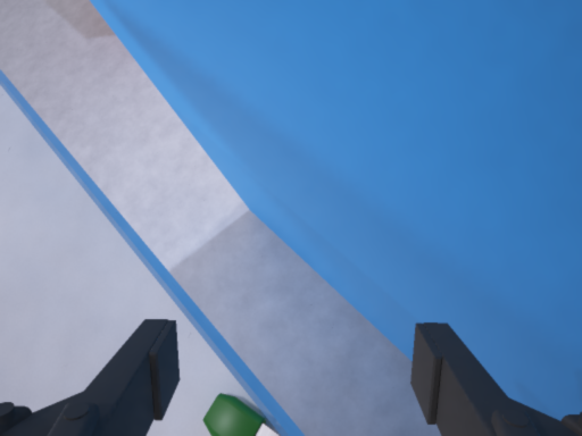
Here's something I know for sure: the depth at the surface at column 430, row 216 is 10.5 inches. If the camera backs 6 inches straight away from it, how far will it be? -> 16.5 inches
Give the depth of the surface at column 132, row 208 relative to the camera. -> 54.6 inches
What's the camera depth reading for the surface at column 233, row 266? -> 47.8 inches
